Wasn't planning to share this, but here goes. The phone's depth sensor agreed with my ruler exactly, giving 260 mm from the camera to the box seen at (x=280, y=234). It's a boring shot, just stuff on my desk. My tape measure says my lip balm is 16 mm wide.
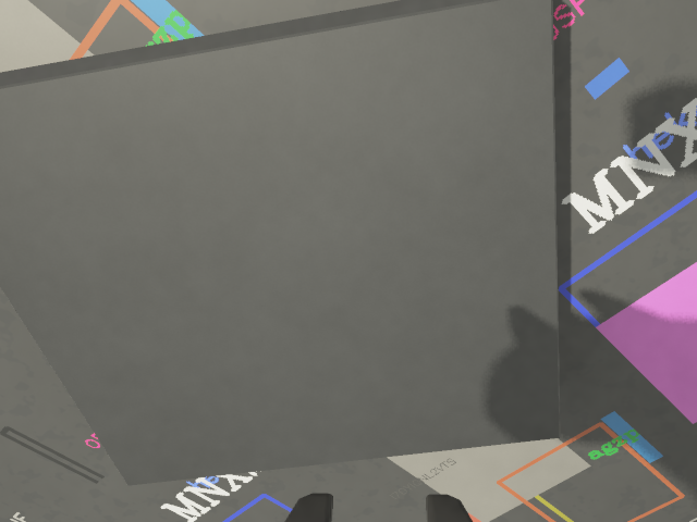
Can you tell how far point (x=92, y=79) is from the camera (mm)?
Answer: 229 mm
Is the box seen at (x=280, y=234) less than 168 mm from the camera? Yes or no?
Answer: No
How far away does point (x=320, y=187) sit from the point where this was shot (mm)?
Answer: 246 mm
